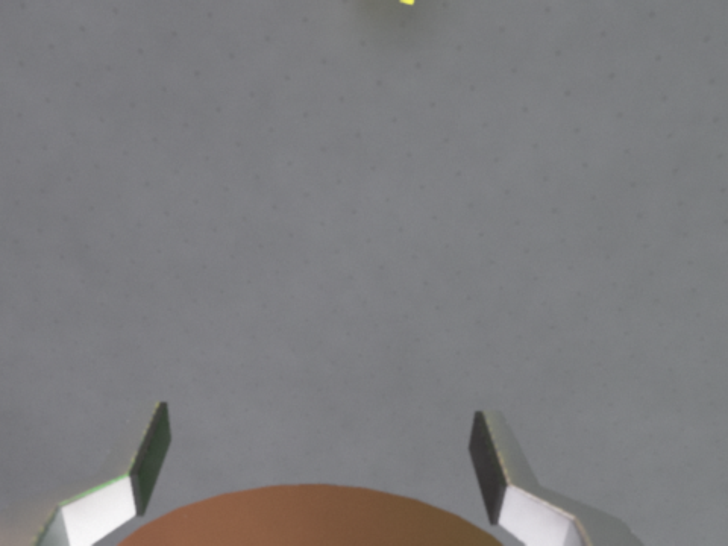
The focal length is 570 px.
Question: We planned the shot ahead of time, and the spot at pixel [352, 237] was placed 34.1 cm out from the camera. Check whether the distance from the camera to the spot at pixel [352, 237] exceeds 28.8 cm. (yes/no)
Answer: Yes.

